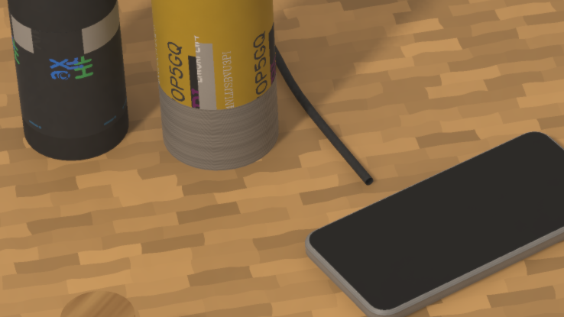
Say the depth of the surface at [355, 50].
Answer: 1.47m
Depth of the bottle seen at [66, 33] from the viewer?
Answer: 1.36m
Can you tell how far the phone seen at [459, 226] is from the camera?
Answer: 1.35m
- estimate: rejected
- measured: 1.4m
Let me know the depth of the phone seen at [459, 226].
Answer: 1.4m
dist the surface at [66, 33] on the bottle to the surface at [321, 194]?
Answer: 0.16m
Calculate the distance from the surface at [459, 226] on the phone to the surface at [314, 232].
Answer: 0.07m
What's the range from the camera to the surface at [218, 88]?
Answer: 1.42m
